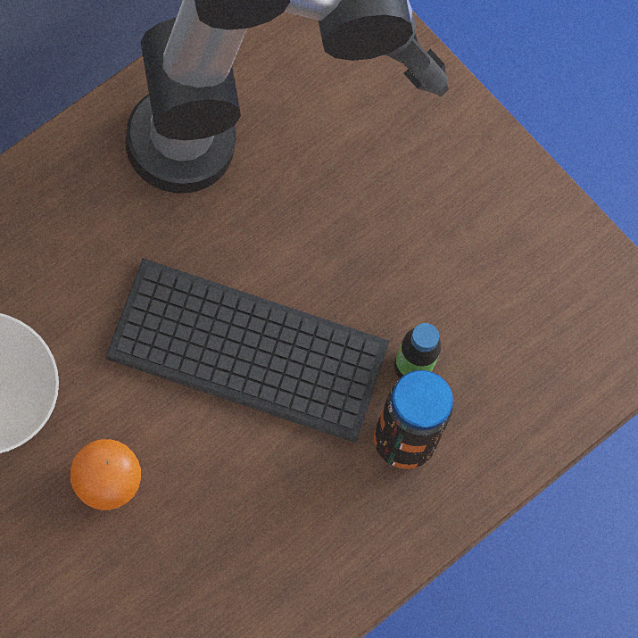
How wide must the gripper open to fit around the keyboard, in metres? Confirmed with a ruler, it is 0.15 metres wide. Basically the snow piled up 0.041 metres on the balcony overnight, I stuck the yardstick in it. 0.15
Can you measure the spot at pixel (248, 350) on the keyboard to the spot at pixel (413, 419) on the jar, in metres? 0.28
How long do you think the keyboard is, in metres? 0.35
